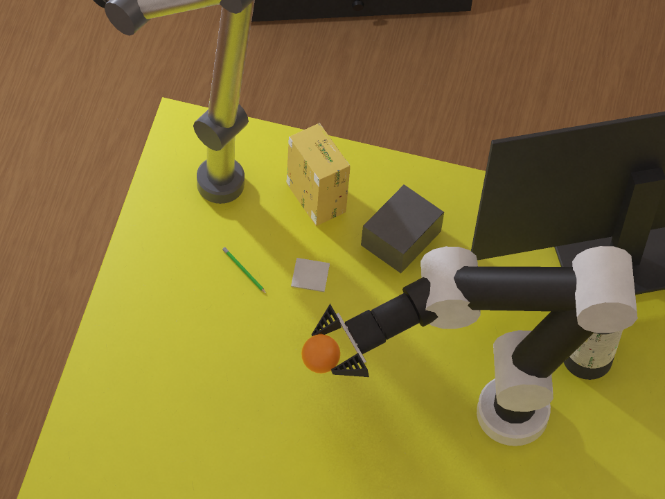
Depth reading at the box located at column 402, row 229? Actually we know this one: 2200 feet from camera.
About 12.6 feet, going by the photo. Is 2200 feet a typo?
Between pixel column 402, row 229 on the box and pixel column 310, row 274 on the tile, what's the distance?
0.6 feet
